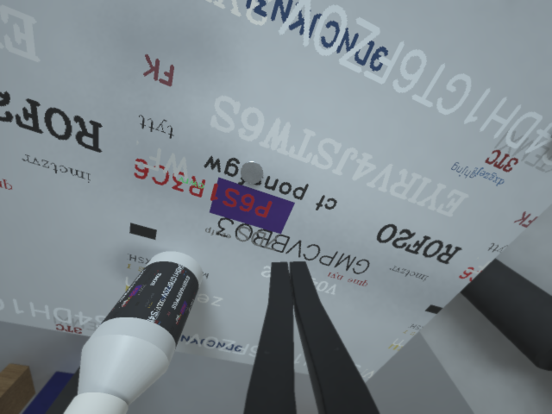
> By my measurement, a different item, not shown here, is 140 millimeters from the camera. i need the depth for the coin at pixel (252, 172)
171 millimeters
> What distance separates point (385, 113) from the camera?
156 millimeters
